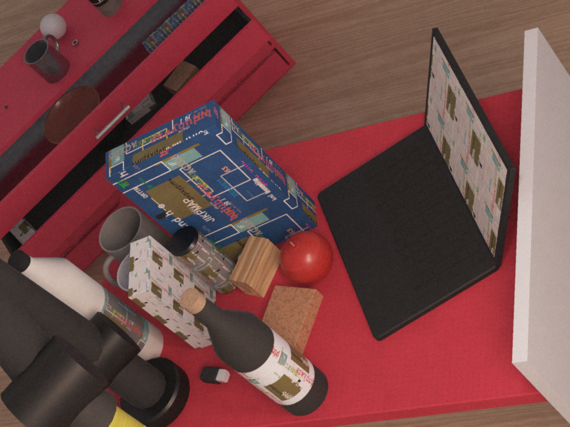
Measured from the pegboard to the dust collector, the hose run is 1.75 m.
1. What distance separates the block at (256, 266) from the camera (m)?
2.12
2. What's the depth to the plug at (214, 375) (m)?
2.09
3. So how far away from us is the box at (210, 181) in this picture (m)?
2.04
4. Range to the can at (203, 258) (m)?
2.11
